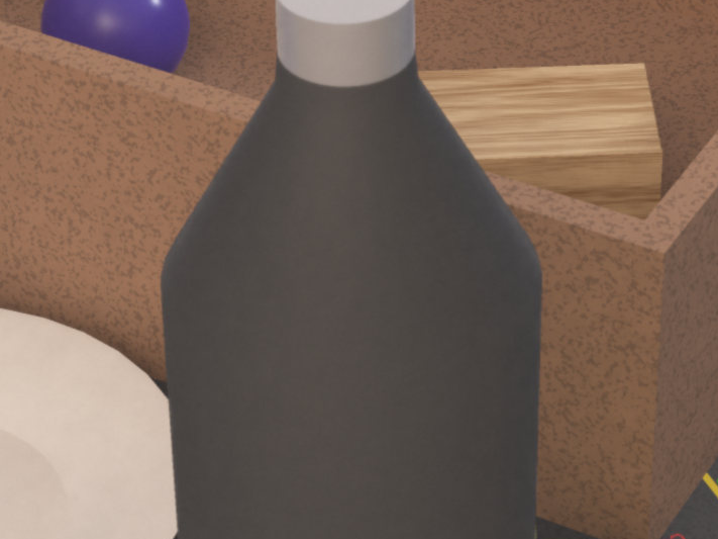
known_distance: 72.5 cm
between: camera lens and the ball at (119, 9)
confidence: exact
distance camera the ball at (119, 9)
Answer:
72.5 cm
